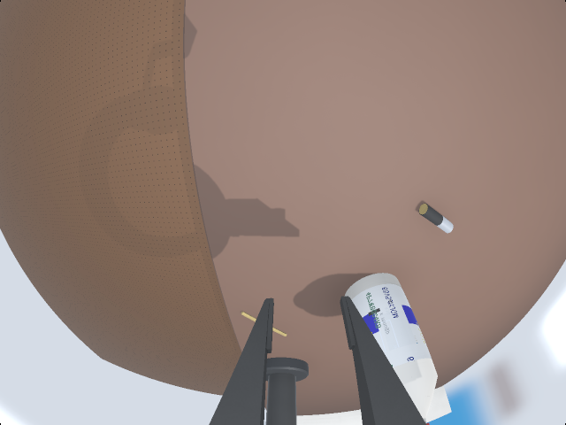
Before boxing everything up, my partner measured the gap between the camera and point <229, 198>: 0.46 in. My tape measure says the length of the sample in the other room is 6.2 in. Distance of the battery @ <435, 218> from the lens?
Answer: 5.9 in
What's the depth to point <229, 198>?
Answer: Roughly 6.2 in. The 0.46 in figure must have the wrong number or unit.
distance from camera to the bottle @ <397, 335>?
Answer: 5.3 in
